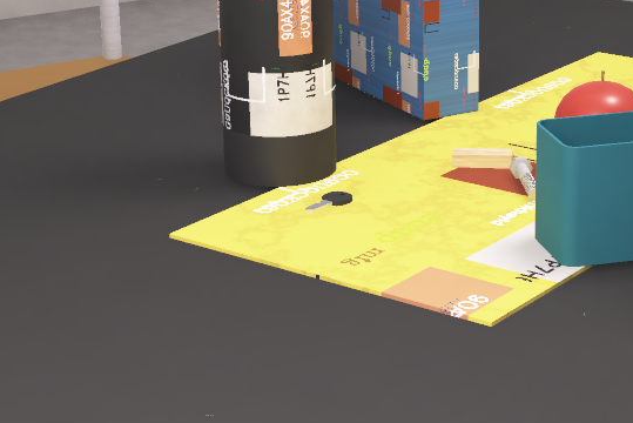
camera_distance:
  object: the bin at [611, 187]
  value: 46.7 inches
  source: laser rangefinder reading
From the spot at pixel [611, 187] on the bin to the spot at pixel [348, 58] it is 19 inches.
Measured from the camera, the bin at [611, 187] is 46.7 inches away.
